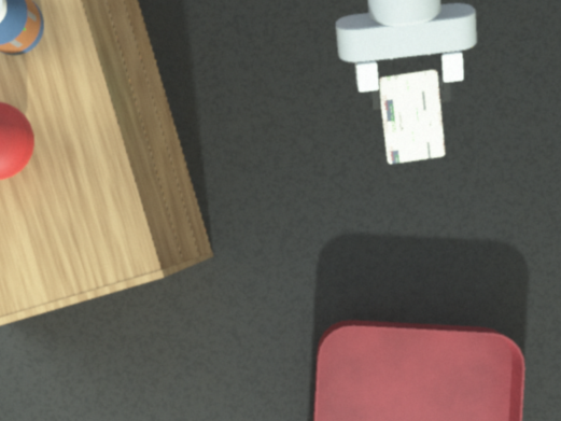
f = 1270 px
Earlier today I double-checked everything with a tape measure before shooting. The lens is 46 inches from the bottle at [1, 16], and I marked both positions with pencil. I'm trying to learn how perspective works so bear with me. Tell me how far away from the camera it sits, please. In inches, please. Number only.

46

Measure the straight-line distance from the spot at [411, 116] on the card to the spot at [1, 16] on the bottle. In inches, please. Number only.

21.3

